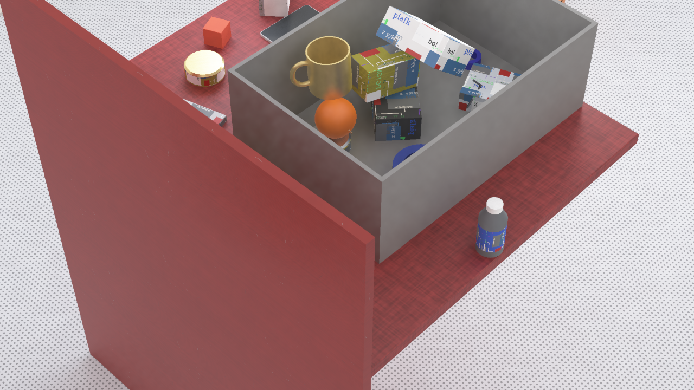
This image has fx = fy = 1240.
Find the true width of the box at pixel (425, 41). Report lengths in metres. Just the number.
0.07
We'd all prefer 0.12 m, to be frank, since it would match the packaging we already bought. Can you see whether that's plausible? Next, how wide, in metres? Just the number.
0.07
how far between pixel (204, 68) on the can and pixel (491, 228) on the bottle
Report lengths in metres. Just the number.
0.74
